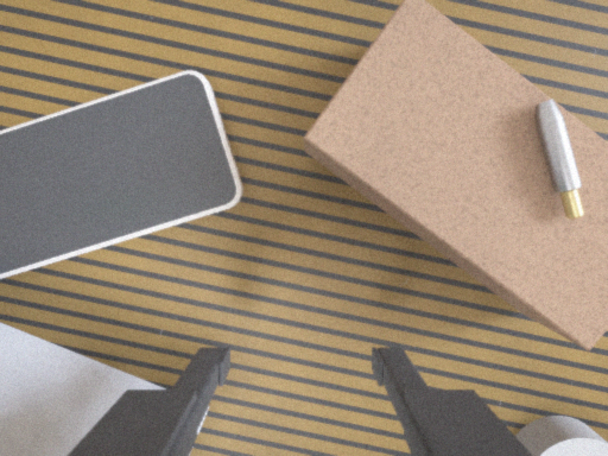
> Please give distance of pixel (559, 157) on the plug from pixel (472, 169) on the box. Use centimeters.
Around 2.9 centimeters, point to point.
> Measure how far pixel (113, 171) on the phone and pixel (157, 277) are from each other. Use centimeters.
It comes to 5.7 centimeters.
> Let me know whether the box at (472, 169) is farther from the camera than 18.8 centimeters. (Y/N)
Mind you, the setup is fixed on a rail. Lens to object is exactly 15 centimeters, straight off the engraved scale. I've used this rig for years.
N
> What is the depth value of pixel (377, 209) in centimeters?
It's 20.3 centimeters away.
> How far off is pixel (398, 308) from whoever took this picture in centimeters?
20.8 centimeters.
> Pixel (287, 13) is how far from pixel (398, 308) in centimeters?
I get 16.1 centimeters.
